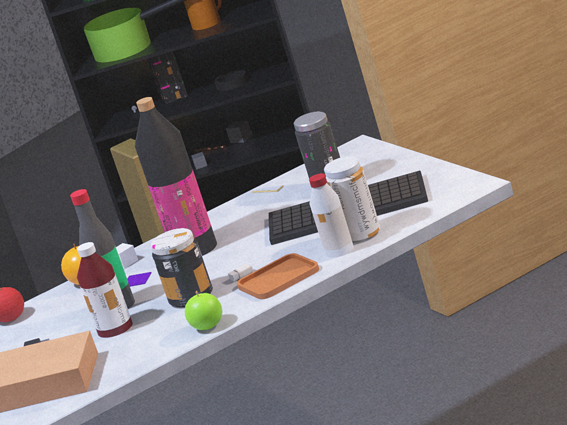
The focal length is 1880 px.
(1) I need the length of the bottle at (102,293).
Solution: 0.17 m
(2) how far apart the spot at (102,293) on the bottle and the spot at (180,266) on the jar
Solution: 0.14 m
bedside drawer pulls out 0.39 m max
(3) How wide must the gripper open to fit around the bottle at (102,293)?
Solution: 0.06 m
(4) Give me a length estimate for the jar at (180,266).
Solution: 0.12 m
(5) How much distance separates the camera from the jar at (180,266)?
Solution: 3.3 m
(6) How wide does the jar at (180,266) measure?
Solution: 0.08 m
